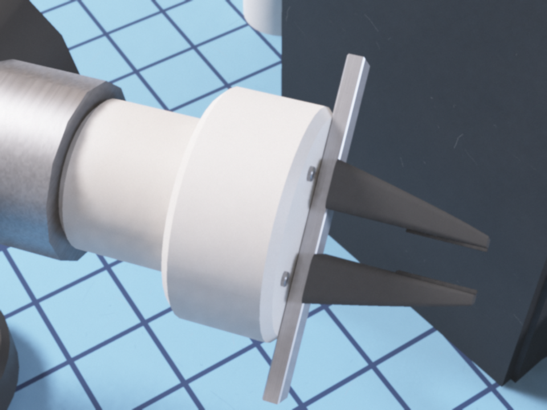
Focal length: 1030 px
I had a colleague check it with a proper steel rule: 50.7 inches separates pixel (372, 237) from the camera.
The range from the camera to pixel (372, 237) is 50.7 inches.
